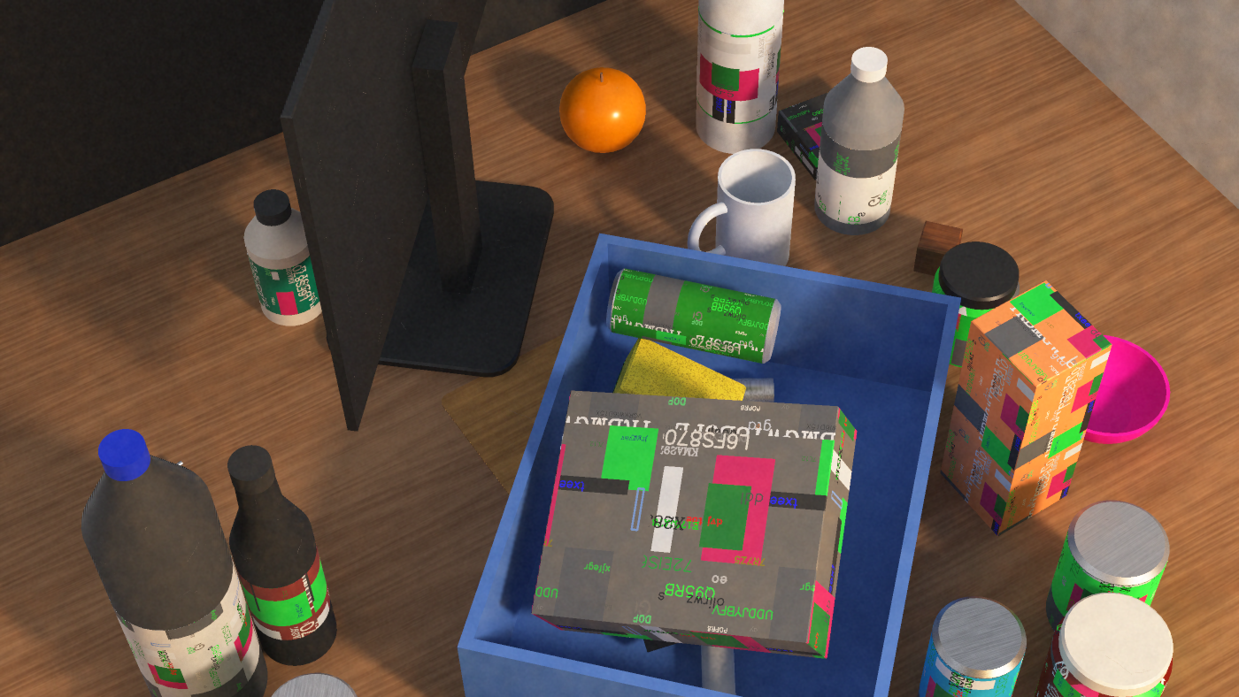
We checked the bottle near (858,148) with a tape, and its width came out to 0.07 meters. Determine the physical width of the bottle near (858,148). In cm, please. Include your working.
True size ≈ 7.0 cm (as stated)
There's nothing to calculate: the width is 7.0 cm.
